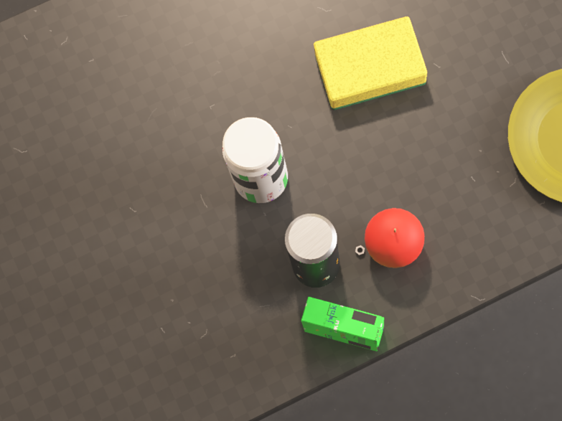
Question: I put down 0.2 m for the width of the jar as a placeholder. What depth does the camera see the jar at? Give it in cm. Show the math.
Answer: Physical span ≈ 5.9 cm
Edges: (229, 170), (281, 150)
Apparent span = sqrt((281 - 229)^2 + (170 - 150)^2) = 56 px
Focal length ≈ 1260 px
Distance = focal length * physical span / apparent span = 1260 * 5.9 / 56 = 132.8 cm
